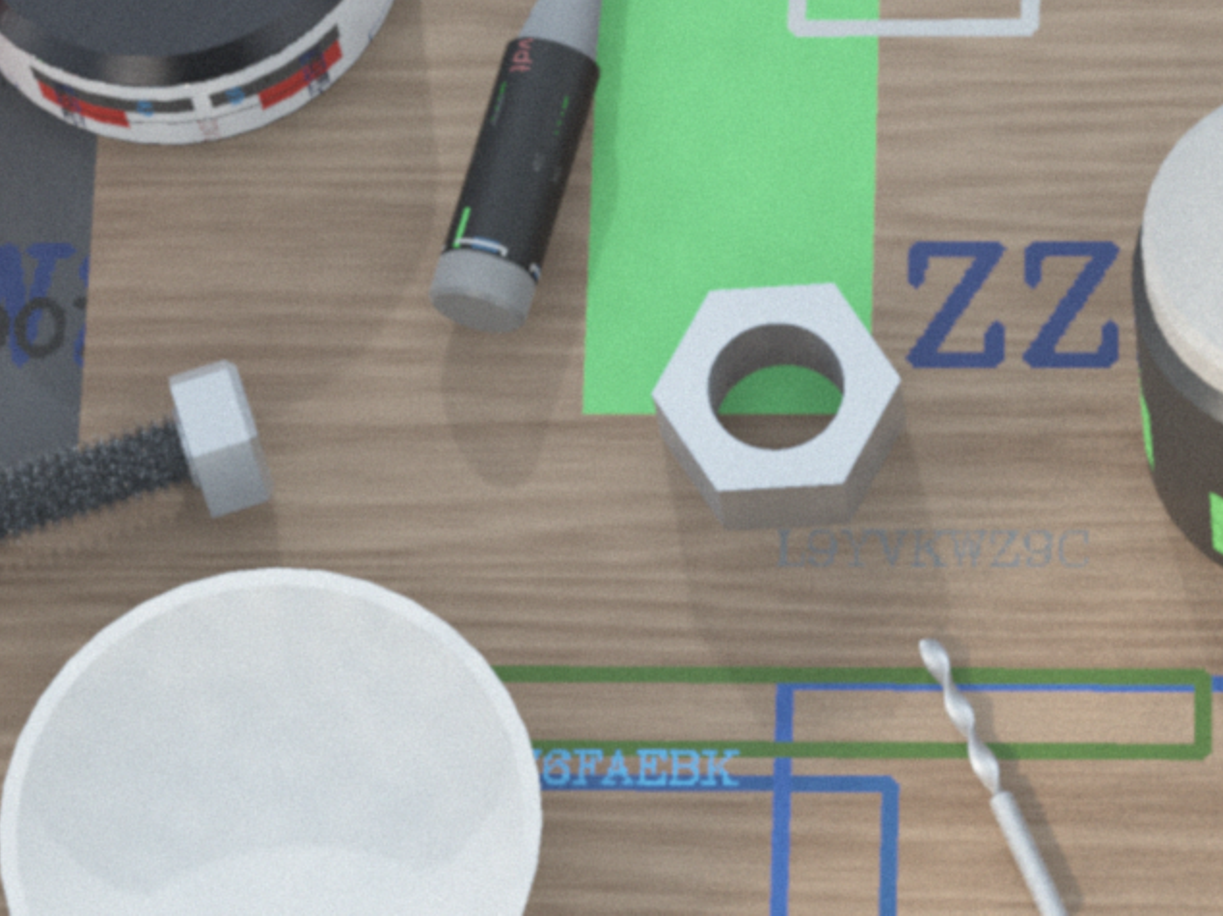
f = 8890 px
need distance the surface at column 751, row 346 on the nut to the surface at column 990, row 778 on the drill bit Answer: ~0.09 m
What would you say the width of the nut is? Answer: ~0.04 m
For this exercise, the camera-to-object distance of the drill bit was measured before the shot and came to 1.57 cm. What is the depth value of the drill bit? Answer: 1.57 cm can't be right. It looks like about 1.57 m.
